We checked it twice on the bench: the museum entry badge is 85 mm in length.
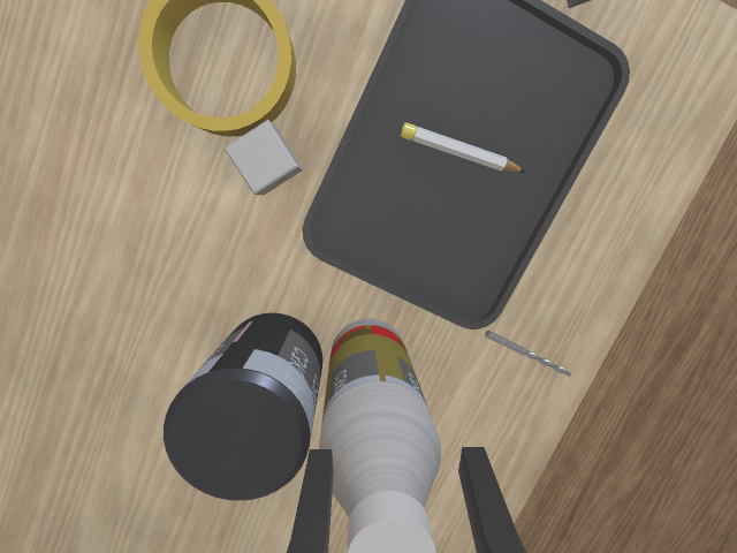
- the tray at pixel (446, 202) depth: 295 mm
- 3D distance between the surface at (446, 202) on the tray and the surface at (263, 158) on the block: 129 mm
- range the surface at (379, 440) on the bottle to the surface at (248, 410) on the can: 73 mm
